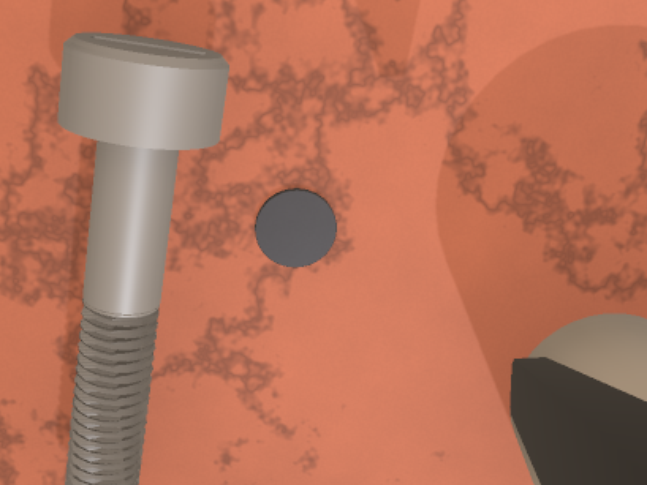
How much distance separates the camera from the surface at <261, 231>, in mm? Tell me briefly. It's roughly 217 mm from the lens.
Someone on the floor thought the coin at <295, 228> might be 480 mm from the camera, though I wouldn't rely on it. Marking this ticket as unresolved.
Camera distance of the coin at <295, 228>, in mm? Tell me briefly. Looks like 217 mm.
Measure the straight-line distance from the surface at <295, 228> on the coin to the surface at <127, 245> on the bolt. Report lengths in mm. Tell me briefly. ~50 mm
